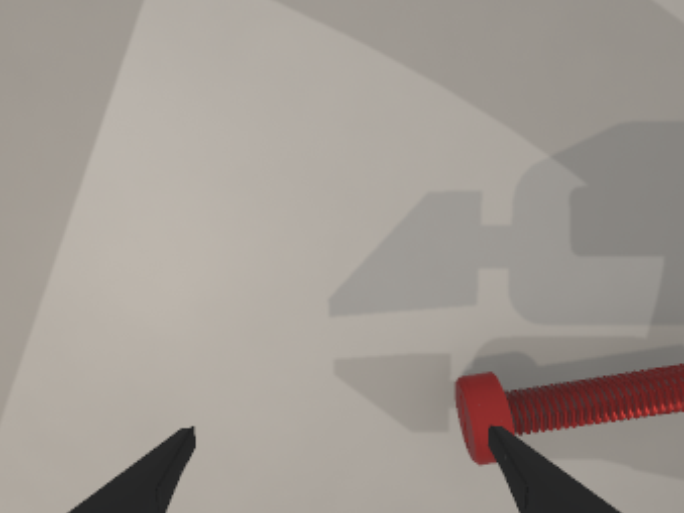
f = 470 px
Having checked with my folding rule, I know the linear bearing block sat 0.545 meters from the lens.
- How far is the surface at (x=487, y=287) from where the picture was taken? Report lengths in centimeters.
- 21.4 centimetres.
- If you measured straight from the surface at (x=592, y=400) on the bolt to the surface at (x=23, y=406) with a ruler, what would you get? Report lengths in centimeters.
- 26.6 centimetres.
